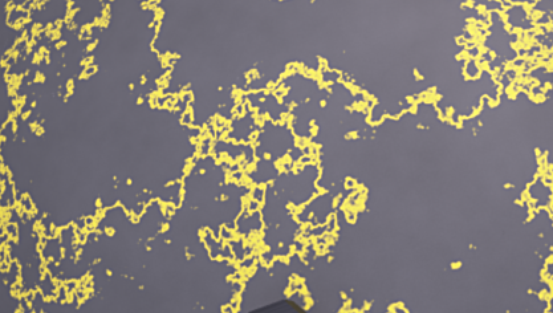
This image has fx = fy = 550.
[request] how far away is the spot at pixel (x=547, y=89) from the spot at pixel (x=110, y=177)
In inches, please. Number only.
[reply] 10
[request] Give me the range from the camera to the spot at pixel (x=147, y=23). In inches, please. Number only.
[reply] 13.9
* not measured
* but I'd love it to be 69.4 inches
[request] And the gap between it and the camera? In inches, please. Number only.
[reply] 13.9
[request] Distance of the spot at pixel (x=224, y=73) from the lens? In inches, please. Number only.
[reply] 12.7
